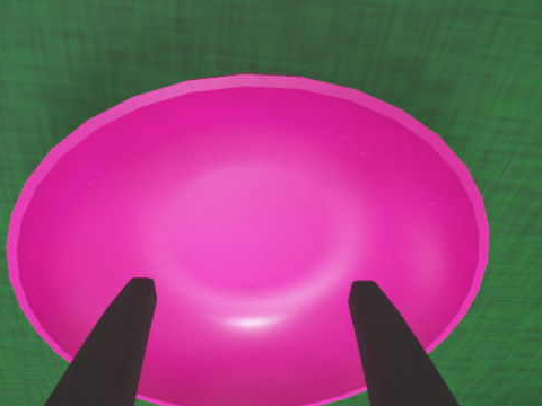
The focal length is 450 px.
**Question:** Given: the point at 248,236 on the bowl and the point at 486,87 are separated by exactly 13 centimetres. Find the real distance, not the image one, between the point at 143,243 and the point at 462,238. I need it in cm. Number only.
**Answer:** 15.4

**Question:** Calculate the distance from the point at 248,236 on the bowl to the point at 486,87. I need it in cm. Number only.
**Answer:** 13

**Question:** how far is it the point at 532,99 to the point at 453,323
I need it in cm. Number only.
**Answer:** 10.9

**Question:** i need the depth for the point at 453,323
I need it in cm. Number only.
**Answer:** 22

